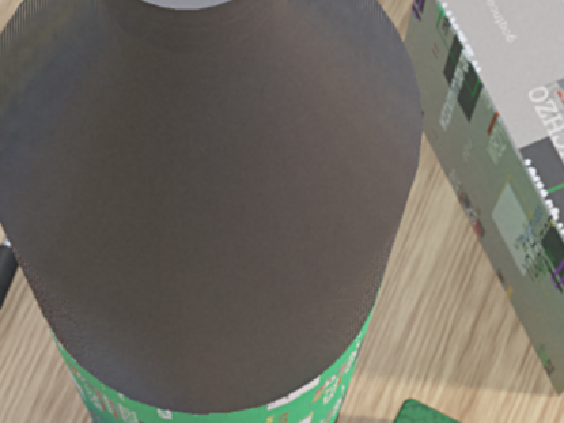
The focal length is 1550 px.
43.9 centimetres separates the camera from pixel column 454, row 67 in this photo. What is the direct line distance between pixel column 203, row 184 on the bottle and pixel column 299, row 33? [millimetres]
27

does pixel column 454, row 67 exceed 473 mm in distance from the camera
nope

